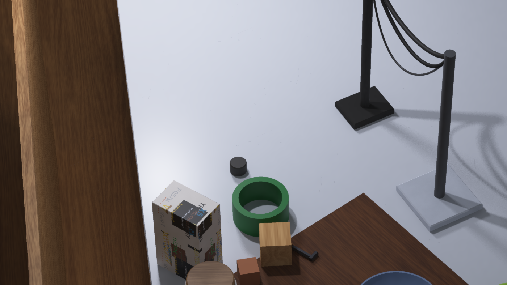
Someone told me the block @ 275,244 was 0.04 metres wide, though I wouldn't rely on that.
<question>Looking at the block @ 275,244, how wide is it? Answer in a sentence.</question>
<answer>For the block @ 275,244, the width is 0.05 metres.</answer>
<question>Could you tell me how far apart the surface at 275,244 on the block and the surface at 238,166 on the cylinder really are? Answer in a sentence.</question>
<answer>A string stretched from the surface at 275,244 on the block to the surface at 238,166 on the cylinder would measure 0.22 metres.</answer>
